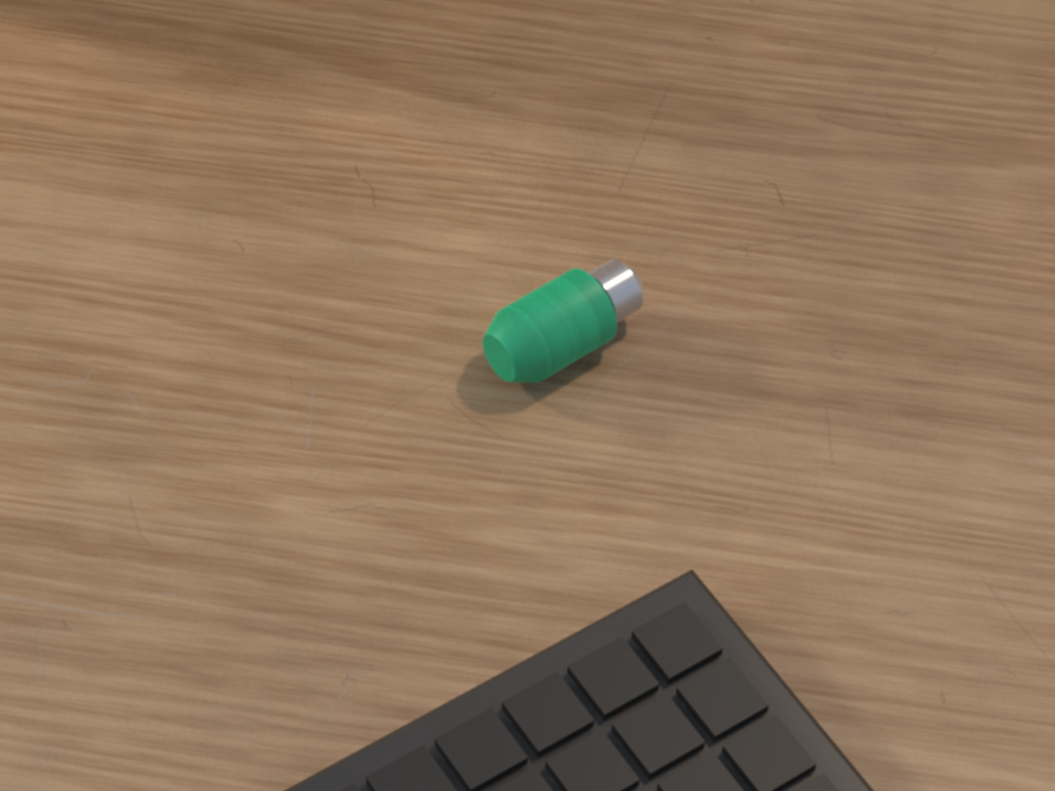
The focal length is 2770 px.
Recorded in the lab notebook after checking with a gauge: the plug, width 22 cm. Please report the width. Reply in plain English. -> Roughly 22 millimeters. The 22 cm figure must have the wrong number or unit.
